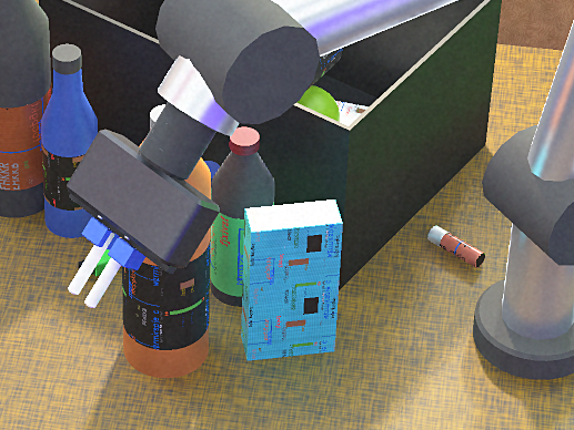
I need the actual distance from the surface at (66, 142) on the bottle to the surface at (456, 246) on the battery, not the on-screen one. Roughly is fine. 0.4m.
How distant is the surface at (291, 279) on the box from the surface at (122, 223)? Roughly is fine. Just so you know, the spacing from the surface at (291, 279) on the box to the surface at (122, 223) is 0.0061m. It looks closer to 0.4m, so I'd double-check that 0.0061m.
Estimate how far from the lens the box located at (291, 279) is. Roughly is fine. 2.4m.
